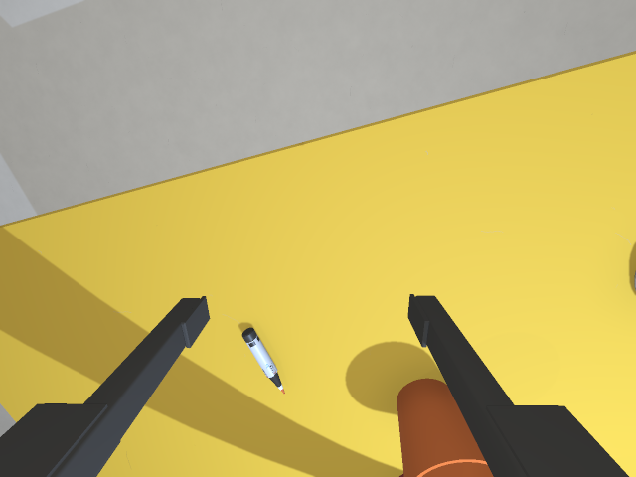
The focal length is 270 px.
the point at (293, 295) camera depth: 26.3 cm
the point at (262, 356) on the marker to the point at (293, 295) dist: 7.2 cm
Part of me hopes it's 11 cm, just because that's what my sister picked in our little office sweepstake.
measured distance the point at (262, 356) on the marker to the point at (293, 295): 7.2 cm
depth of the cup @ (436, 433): 22.9 cm
